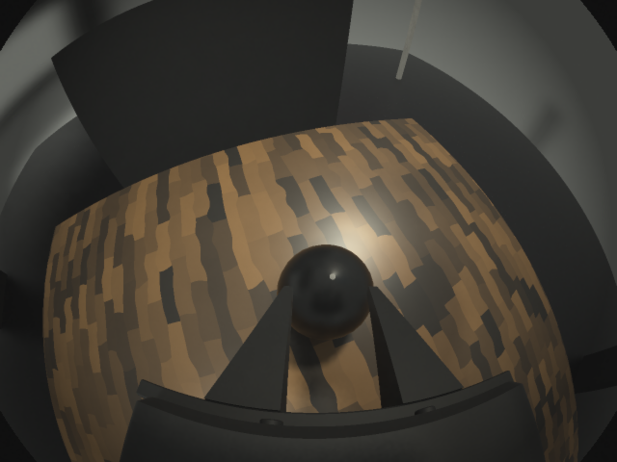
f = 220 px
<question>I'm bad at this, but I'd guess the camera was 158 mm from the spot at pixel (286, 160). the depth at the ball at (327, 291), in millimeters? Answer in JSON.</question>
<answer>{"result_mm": 117}</answer>
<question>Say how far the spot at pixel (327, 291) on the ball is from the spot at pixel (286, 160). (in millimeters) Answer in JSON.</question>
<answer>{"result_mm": 193}</answer>
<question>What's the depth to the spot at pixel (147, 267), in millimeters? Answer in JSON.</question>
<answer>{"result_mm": 182}</answer>
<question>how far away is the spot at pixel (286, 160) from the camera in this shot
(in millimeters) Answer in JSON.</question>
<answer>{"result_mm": 263}</answer>
